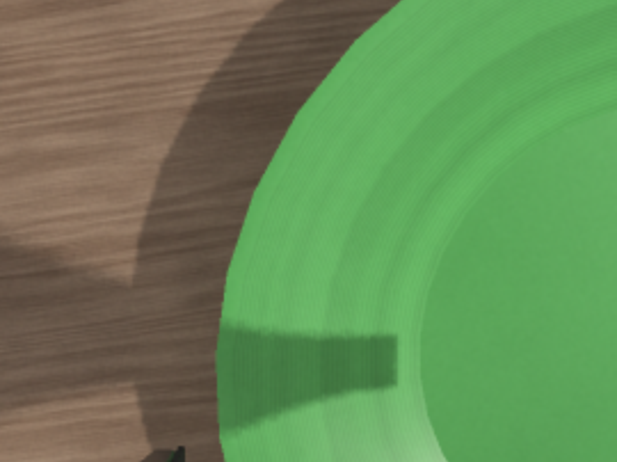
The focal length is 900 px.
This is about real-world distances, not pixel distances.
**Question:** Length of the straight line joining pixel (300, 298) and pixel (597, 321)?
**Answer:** Roughly 6.4 cm

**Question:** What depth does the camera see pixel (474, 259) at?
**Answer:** Roughly 18.5 cm

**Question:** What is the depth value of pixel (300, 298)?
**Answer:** Roughly 17.5 cm

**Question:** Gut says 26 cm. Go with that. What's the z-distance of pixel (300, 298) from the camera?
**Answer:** Roughly 17.5 cm

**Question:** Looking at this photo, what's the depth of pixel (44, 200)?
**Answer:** Roughly 18.9 cm

